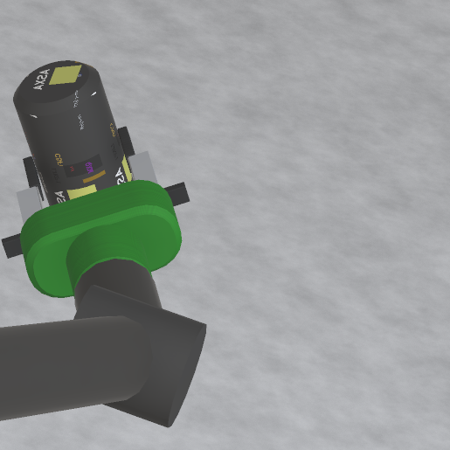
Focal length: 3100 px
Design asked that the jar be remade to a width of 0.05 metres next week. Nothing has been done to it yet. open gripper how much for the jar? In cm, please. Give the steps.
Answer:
Distance from the camera ≈ 210.3 cm
Edges: (28, 143), (111, 115)
Size in pixels = √((111 − 28)² + (143 − 115)²) = 88 px
Real size = distance from the camera × size in pixels / focal length = 210.3 × 88 / 3100 = 6.0 cm
